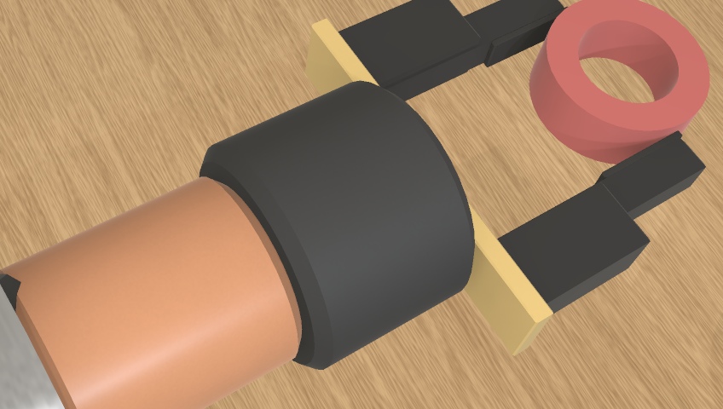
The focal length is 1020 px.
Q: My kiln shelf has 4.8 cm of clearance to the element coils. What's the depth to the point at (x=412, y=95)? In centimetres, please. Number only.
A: 31.3
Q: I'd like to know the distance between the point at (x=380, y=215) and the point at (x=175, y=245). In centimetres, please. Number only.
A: 5
